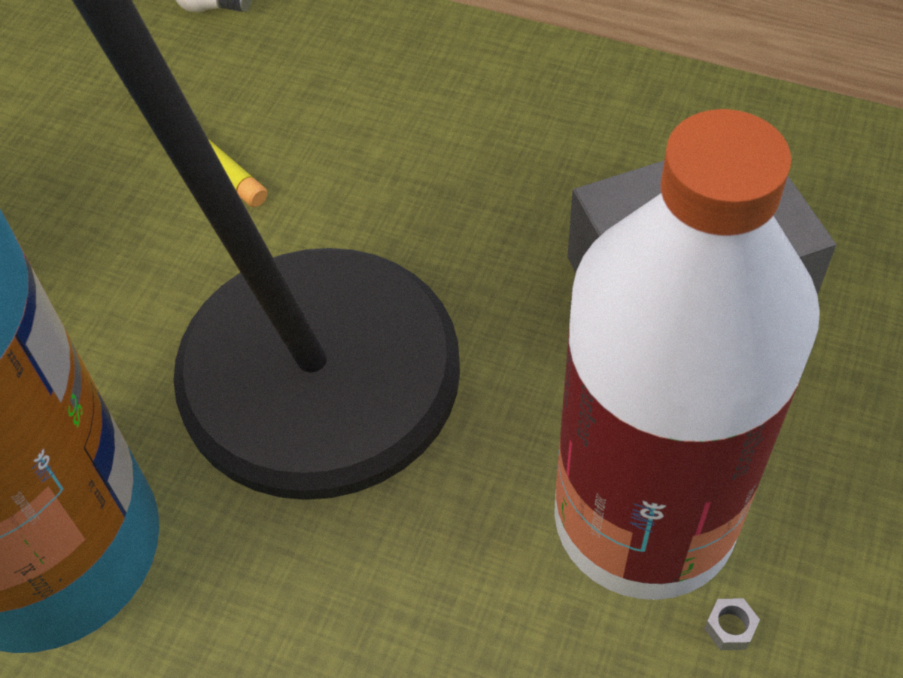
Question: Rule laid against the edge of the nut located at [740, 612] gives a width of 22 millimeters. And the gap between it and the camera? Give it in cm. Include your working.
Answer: Physical span = 2.2 cm (given)
Edges: (710, 615), (753, 634)
Span in pixels = sqrt((753 - 710)**2 + (634 - 615)**2) = 47 px
Focal length ~ 1200 px
Distance = focal length * physical span / span in pixels = 1200 * 2.2 / 47 = 56.2 cm
